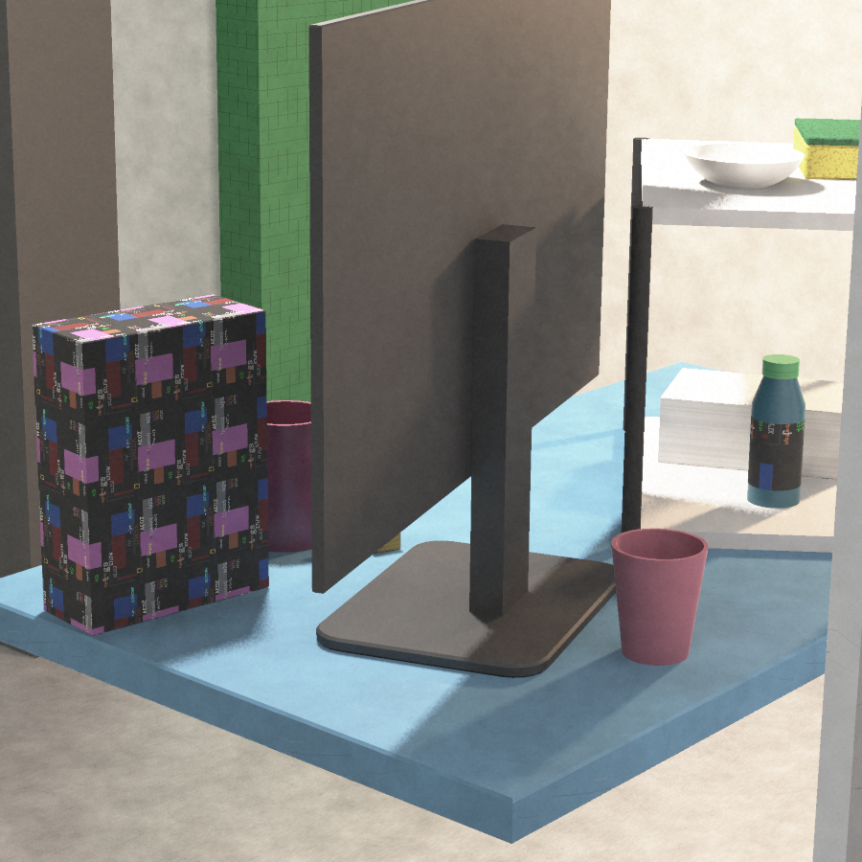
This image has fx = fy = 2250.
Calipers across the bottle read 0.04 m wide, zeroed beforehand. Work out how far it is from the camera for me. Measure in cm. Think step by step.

True size = 4.0 cm (your figure)
Edges: (750, 429), (803, 432)
Size in pixels = sqrt((803 - 750)**2 + (432 - 429)**2) = 53 px
Distance from the camera = focal length * true size / size in pixels = 2250 * 4.0 / 53 = 169.8 cm
